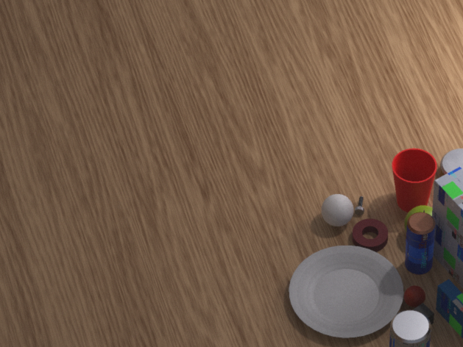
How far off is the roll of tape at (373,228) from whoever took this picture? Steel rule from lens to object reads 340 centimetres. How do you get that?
Depth ≈ 340.0 cm, as given
No estimate is needed, so the answer is 340.0 cm.
